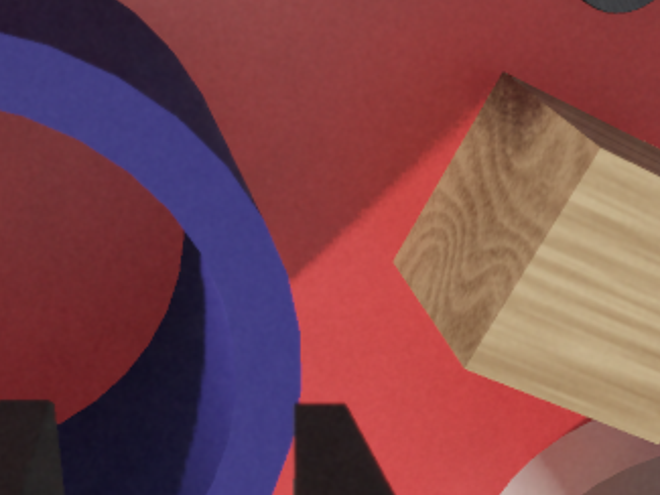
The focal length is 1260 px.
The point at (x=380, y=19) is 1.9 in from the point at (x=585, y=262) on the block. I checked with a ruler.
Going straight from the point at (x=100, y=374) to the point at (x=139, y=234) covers 1 in.
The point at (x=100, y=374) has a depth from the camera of 8 in.
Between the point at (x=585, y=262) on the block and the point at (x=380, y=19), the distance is 1.9 in.
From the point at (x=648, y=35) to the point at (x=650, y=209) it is 1.6 in.
